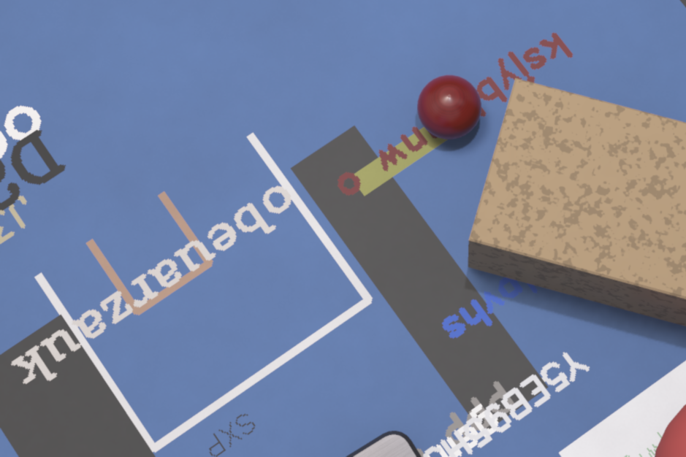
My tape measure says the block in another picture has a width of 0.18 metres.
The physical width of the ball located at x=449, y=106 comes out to 0.03 metres.
